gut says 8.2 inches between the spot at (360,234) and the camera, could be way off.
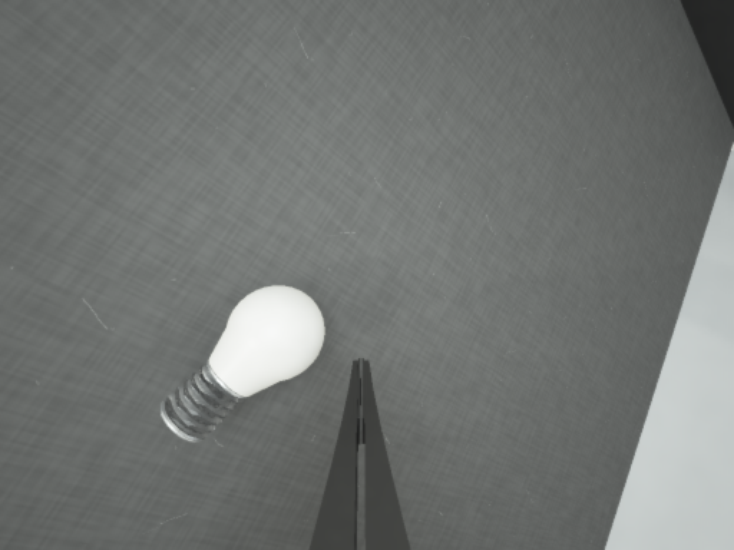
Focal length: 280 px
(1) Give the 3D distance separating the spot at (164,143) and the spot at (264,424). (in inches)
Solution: 6.3
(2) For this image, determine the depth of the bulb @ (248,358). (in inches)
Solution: 4.8
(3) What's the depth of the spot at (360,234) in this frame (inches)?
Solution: 7.3
